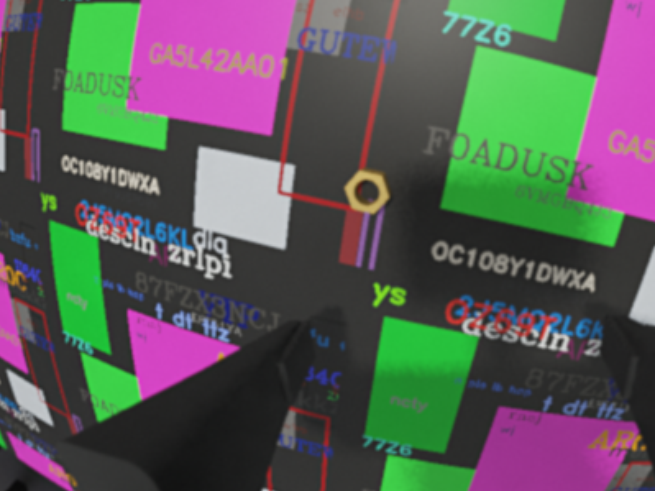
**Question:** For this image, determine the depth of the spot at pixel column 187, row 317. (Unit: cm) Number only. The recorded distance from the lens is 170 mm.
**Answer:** 17

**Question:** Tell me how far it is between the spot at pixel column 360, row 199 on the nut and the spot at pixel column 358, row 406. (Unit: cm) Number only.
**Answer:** 7.8

